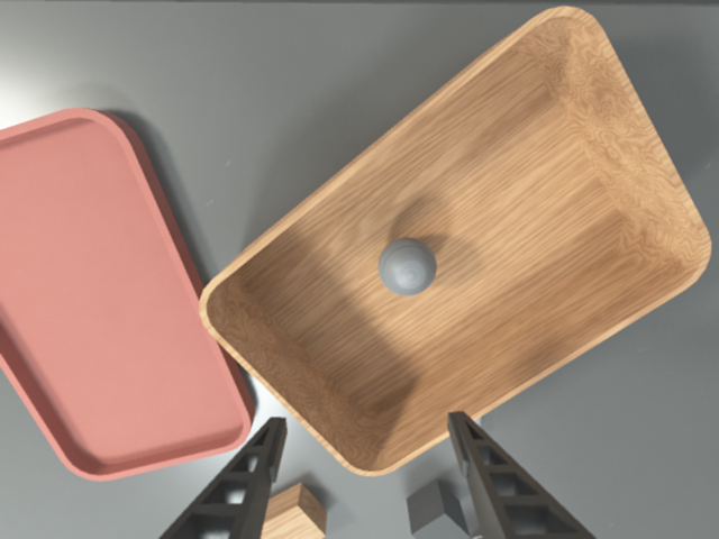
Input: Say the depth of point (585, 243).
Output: 28.3 cm.
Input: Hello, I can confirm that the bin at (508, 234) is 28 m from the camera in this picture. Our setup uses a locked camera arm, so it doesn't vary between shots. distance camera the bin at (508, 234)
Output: Roughly 28 cm. The 28 m figure must have the wrong number or unit.
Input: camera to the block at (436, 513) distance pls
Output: 32.3 cm.
